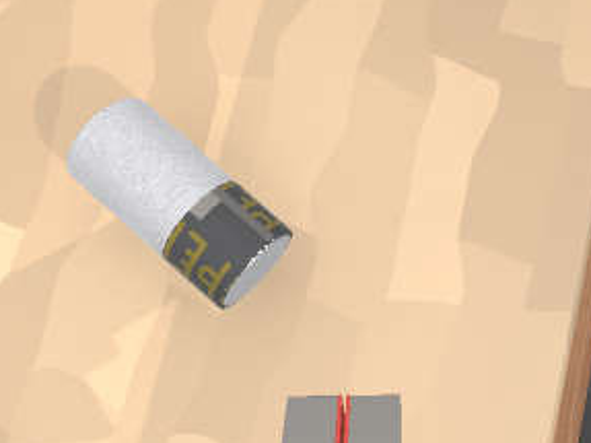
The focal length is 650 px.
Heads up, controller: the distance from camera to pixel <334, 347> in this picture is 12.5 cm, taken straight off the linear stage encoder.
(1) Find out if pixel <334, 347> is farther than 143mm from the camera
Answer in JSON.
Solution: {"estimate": false}
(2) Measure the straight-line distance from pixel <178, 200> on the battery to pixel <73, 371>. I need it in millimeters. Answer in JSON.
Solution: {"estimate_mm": 41}
